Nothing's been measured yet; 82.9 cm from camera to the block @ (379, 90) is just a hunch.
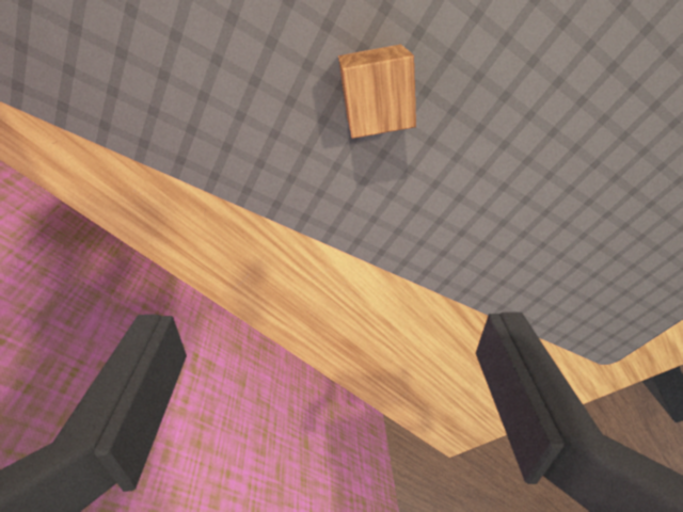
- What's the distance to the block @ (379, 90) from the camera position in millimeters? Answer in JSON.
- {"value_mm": 185}
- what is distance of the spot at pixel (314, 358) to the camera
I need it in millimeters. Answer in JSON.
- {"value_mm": 363}
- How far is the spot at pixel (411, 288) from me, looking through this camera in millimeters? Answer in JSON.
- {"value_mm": 315}
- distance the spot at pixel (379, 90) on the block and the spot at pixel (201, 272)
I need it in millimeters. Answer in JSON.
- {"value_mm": 189}
